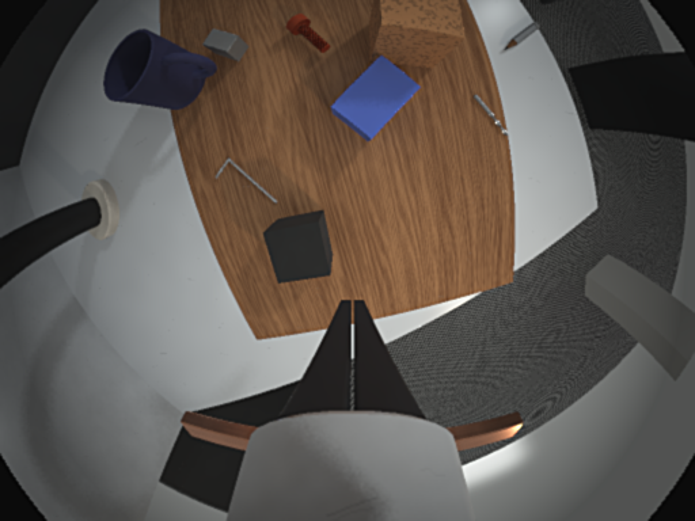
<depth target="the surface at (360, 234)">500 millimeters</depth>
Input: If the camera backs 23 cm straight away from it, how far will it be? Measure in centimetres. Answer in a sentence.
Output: It works out to 73 cm.
